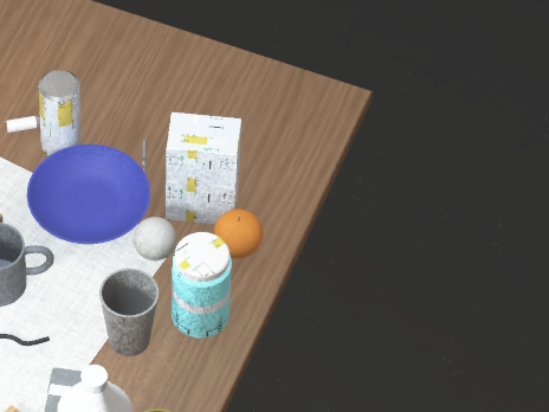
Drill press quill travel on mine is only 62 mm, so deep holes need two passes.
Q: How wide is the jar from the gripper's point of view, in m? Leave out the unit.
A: 0.07
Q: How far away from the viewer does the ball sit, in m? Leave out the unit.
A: 3.77
